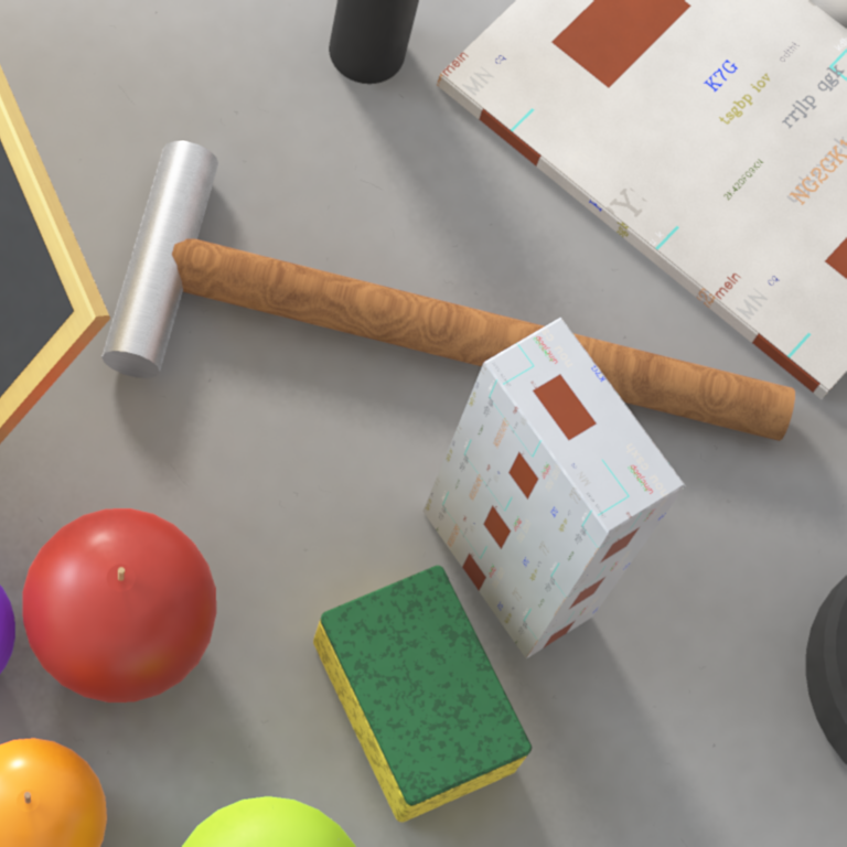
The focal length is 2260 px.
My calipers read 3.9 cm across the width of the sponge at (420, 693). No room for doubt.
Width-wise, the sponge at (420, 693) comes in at 3.9 cm.
